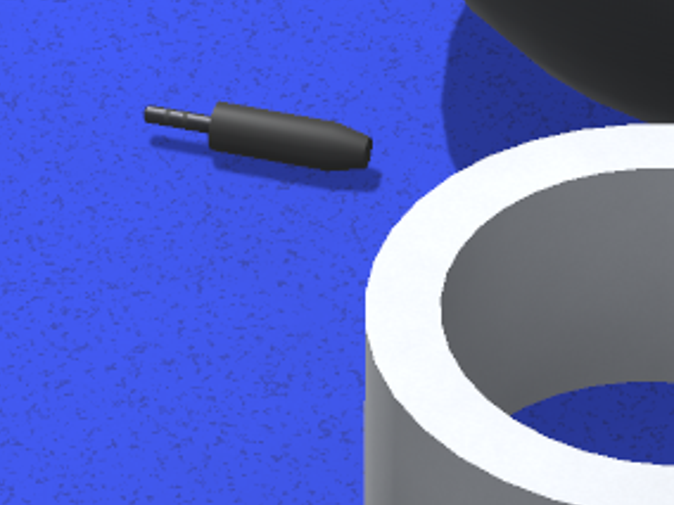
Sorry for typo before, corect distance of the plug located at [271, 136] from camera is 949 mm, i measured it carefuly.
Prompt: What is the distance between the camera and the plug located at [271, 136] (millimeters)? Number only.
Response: 949

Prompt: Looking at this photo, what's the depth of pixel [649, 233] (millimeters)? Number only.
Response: 869

